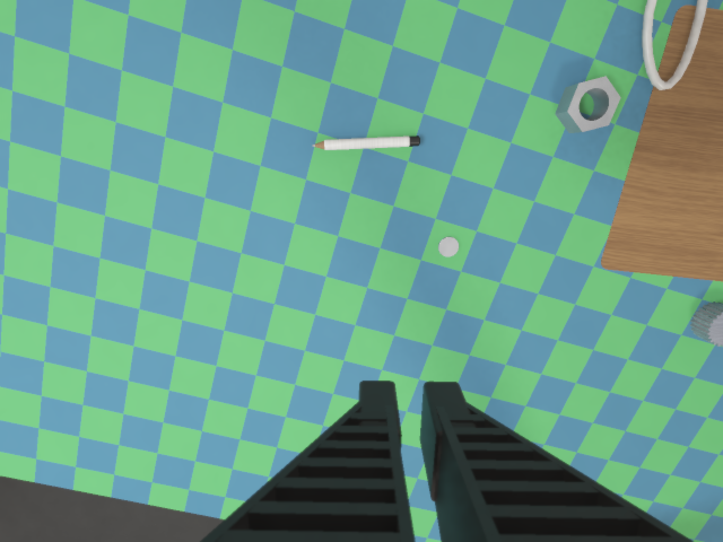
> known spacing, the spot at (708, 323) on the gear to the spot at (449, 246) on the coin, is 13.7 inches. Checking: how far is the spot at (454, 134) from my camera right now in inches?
17.1 inches from the camera.
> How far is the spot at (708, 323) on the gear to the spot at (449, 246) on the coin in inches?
The answer is 13.7 inches.
